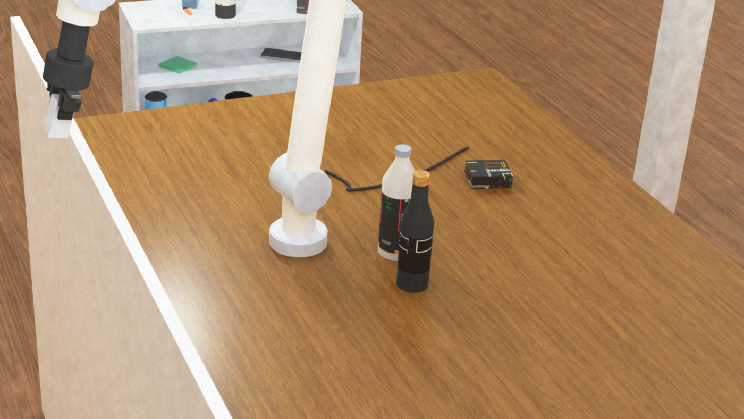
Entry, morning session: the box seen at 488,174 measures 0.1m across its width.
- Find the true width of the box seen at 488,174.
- 0.1m
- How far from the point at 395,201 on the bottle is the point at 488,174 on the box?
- About 0.4m
